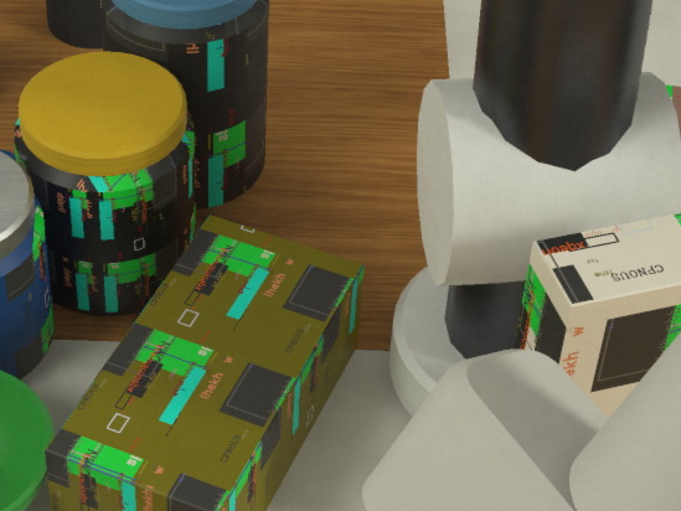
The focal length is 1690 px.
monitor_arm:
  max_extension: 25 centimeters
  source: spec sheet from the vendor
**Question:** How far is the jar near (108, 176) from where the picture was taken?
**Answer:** 81 centimeters

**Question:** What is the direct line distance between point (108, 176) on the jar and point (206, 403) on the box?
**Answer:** 13 centimeters

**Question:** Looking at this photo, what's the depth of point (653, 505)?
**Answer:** 47 centimeters

